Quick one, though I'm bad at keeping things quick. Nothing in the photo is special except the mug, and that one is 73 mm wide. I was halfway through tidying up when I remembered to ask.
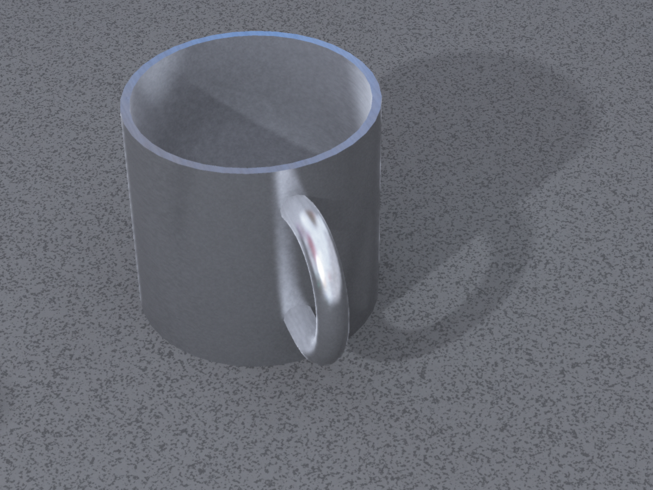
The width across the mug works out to 73 mm.
